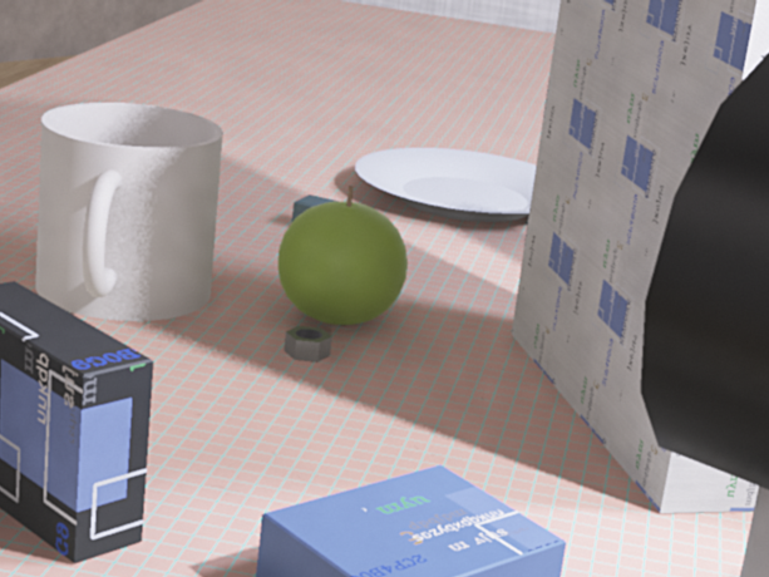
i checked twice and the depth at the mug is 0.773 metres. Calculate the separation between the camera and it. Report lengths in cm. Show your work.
Depth: about 77.3 cm (from the question)
So the depth is 77.3 cm.
